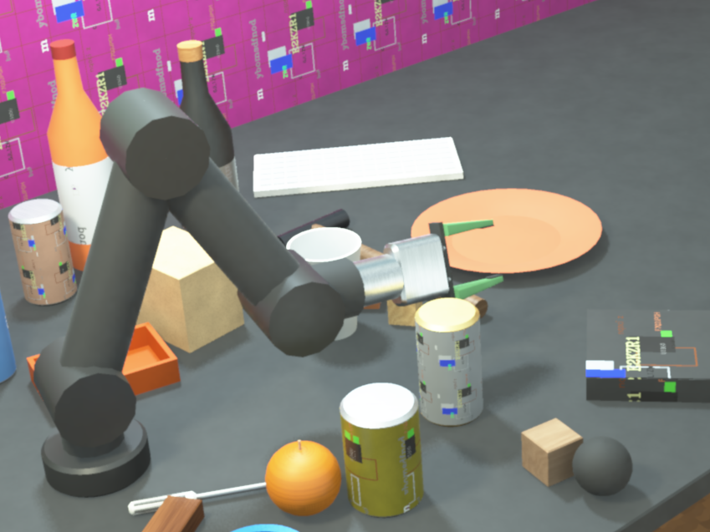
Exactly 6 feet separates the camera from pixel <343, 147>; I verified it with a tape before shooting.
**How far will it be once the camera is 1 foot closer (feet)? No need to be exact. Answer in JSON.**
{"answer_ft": 5}

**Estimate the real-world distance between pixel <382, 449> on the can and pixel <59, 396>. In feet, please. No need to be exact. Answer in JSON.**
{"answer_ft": 1}

